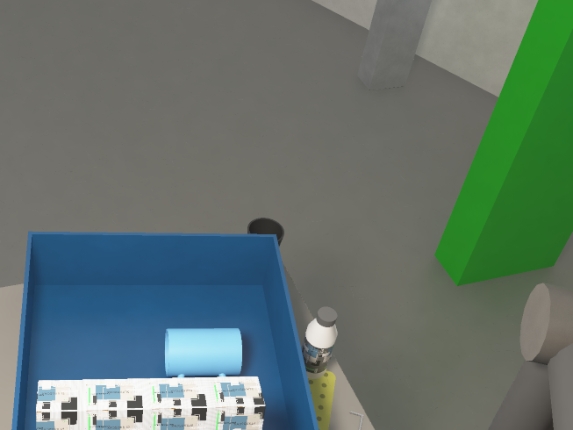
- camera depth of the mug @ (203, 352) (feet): 4.1
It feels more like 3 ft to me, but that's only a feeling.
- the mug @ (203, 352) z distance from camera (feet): 4.1
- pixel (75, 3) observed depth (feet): 11.7
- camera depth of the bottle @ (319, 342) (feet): 4.2
